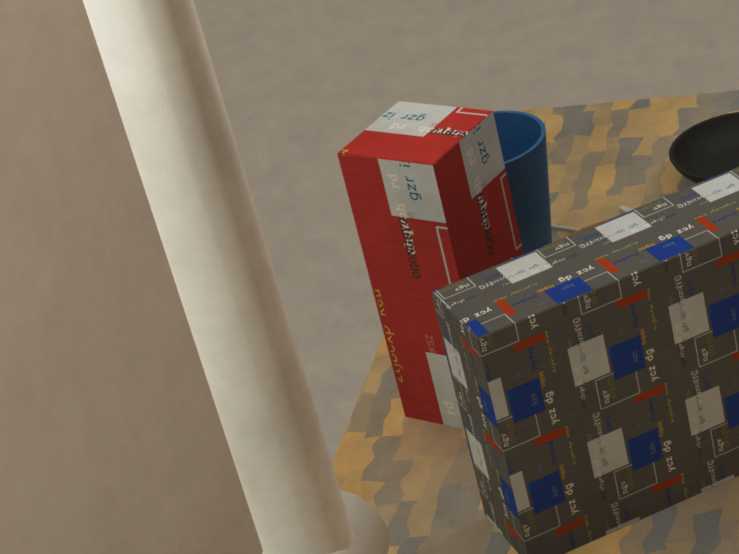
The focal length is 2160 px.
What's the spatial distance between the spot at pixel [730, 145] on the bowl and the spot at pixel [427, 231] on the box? 400 mm.
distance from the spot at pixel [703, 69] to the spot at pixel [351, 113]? 634 mm.
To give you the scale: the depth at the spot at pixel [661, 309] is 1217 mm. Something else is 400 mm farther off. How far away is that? 1617 mm.
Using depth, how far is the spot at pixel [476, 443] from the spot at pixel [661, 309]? 138 mm.
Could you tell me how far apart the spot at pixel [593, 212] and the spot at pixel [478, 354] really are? 437 mm.
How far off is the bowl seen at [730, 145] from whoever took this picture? 1631 mm.
